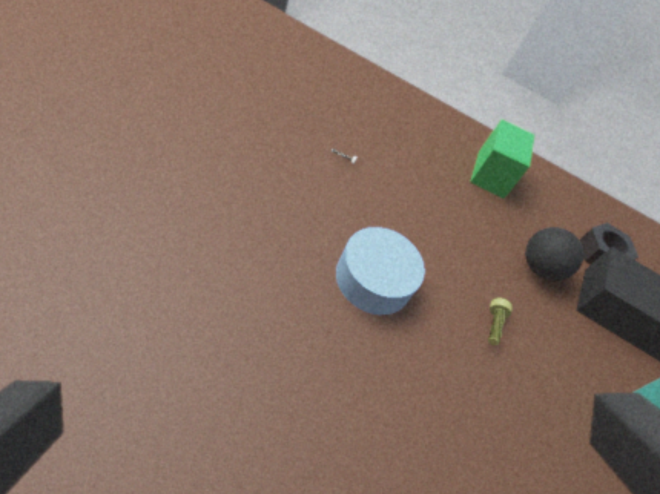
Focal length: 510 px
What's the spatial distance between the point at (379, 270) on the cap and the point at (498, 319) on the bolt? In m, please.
0.095
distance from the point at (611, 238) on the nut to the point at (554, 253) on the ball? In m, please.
0.103
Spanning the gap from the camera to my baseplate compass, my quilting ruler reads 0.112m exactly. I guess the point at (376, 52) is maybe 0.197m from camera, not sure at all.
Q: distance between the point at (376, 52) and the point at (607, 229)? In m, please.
2.037
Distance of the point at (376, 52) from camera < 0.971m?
nope
